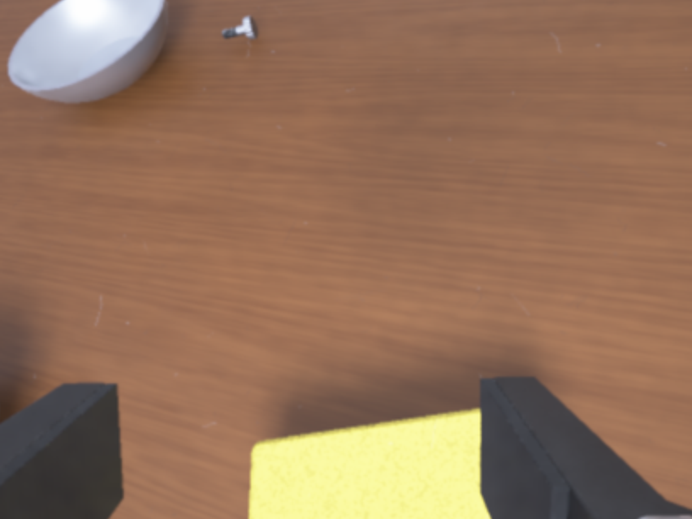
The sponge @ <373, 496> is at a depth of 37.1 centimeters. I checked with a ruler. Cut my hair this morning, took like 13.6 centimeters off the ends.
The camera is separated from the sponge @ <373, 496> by 37.1 centimeters.
